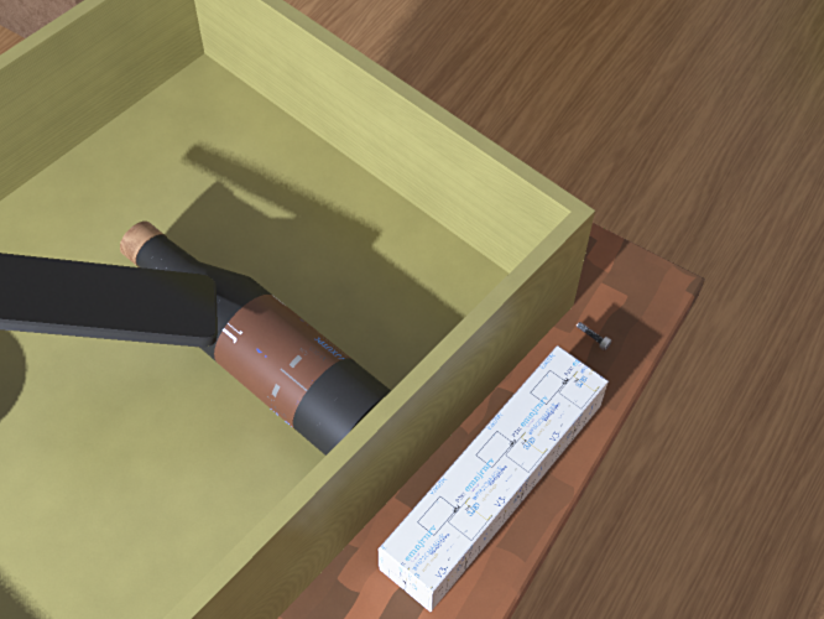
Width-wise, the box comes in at 1.9 in.
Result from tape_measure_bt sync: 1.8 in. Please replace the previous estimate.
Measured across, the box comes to 1.8 in.
